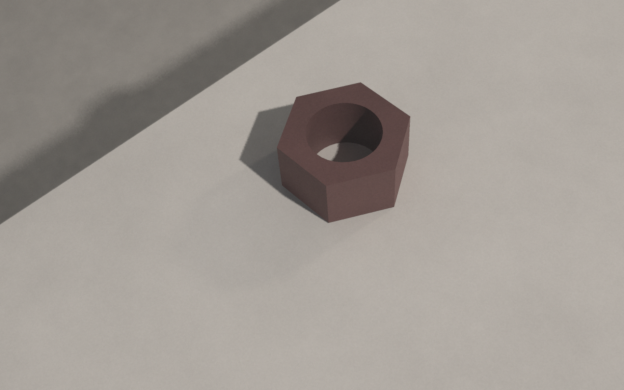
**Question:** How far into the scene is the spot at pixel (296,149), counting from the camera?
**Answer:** 28.2 cm

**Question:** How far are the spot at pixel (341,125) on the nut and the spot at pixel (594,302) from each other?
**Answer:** 10 cm

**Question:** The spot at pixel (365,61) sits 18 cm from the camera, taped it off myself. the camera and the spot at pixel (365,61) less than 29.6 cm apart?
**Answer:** yes

